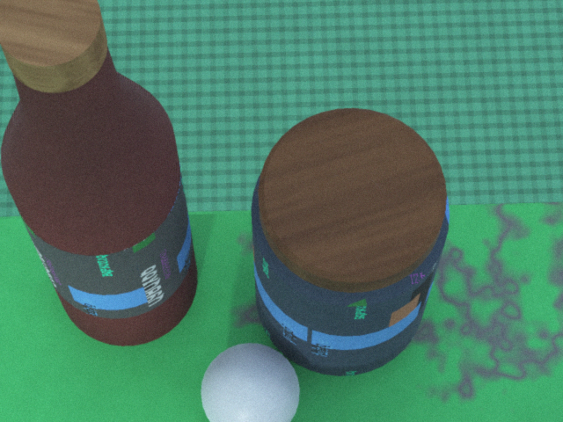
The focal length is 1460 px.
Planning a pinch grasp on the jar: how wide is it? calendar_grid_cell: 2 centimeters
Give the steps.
Distance from the camera ≈ 52.6 cm
Edges: (253, 246), (446, 236)
Size in the image = √((446 − 253)² + (246 − 236)²) = 193 px
Physical size = distance from the camera × size in the image ÷ focal length = 52.6 × 193 ÷ 1460 = 7.0 cm
